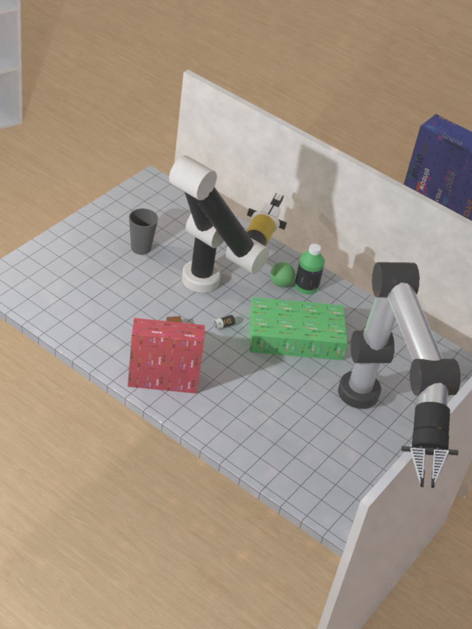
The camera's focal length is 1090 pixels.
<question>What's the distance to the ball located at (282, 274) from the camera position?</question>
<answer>286 centimeters.</answer>
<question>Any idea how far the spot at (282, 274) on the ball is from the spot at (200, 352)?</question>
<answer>46 centimeters.</answer>
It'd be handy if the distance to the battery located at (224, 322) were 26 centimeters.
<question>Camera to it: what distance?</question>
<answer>275 centimeters.</answer>
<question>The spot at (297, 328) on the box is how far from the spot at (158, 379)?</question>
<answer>38 centimeters.</answer>
